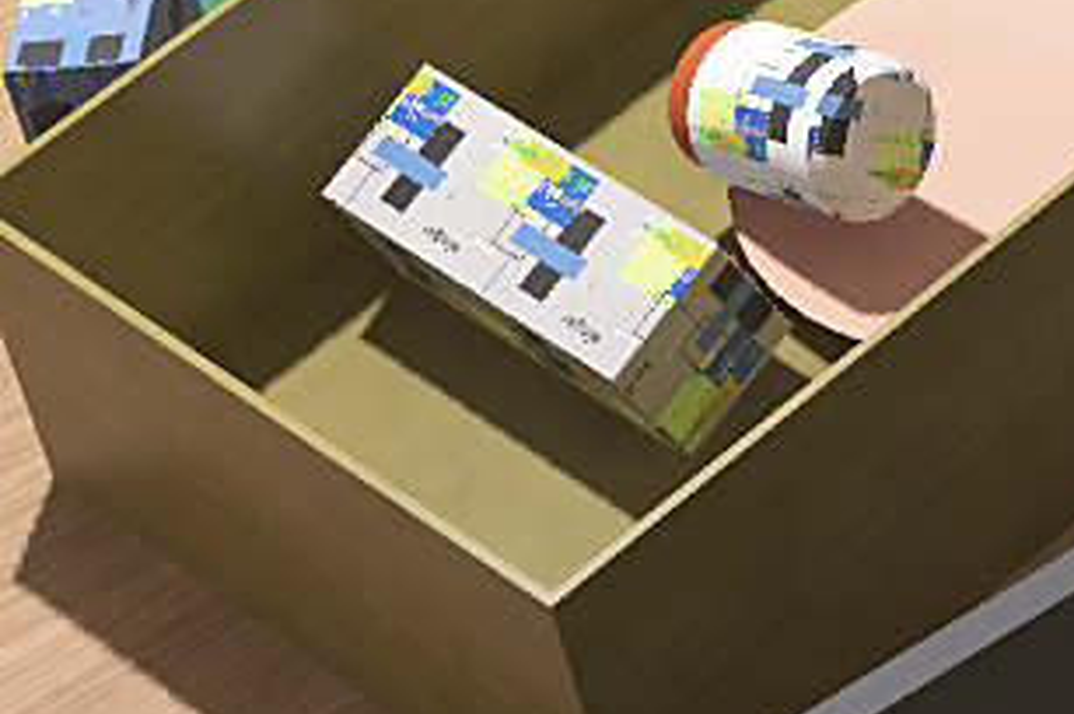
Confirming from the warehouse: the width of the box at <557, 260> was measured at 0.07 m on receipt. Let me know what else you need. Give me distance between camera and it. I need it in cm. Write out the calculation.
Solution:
Real size = 7.0 cm (from the question)
Edge pixels: (507, 337), (609, 178)
Size in the image = sqrt((609 - 507)^2 + (337 - 178)^2) = 189 px
Focal length ≈ 7450 px
Distance from the camera = focal length * real size / size in the image = 7450 * 7.0 / 189 = 275.9 cm
